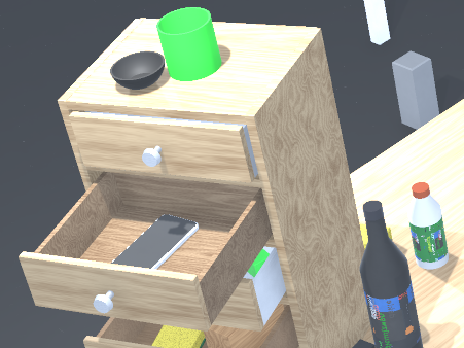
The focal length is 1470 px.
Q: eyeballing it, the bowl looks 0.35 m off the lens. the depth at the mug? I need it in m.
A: 2.09 m
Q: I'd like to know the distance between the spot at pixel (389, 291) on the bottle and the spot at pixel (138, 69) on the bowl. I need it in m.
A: 0.52 m
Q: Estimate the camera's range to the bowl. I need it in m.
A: 2.16 m
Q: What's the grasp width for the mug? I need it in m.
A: 0.08 m
